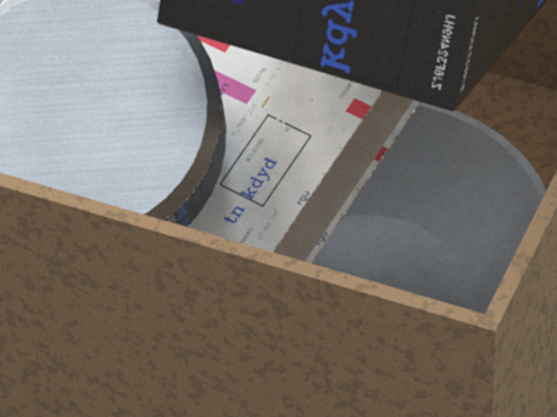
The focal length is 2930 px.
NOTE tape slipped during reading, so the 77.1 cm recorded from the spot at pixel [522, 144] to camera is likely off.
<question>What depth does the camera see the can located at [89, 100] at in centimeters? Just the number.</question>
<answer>88.1</answer>
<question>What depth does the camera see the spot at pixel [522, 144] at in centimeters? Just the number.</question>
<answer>105.4</answer>
